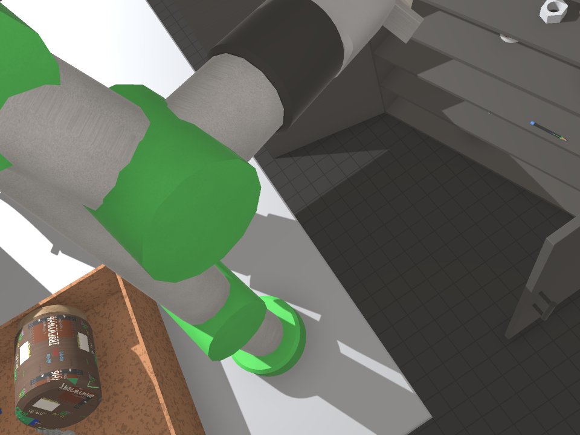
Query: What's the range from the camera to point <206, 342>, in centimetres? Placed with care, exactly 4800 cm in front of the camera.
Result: About 44 cm, going by the photo. Is 4800 cm a typo?
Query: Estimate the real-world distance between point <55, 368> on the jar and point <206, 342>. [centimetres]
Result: 24 cm
